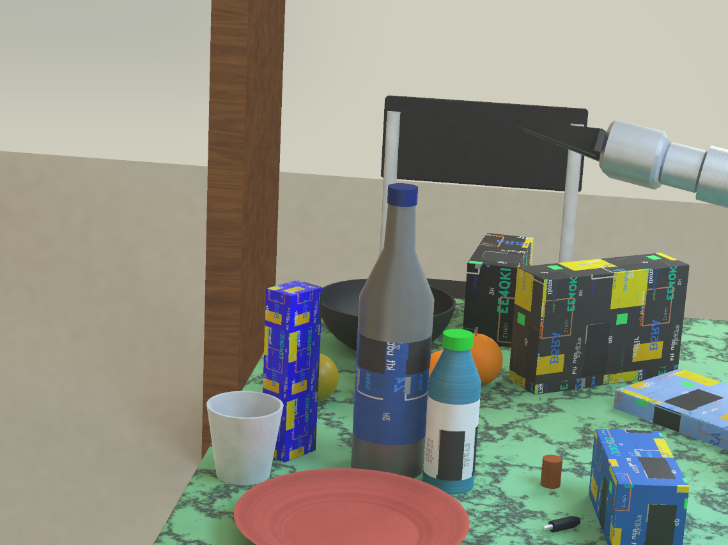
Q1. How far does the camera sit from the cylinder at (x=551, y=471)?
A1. 5.3 ft

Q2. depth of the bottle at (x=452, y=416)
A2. 5.1 ft

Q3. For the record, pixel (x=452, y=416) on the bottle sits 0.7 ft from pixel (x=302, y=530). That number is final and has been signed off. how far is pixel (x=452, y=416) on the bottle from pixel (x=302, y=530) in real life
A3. 0.7 ft

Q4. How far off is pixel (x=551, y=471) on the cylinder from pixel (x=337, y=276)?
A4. 12.2 ft

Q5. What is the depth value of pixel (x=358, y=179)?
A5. 22.8 ft

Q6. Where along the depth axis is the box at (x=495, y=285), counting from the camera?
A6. 7.3 ft

